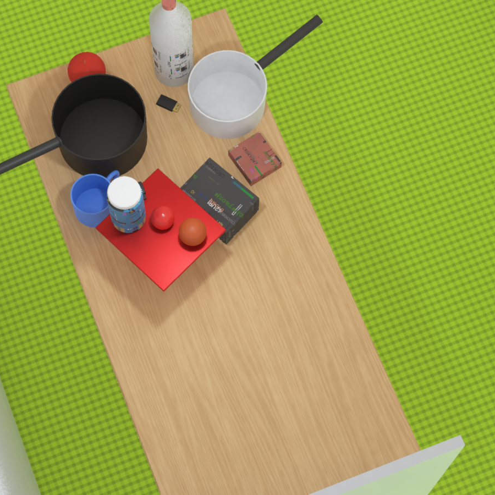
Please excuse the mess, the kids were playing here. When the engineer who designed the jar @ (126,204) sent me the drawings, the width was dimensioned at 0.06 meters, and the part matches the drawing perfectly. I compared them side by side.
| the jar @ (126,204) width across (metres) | 0.06 |
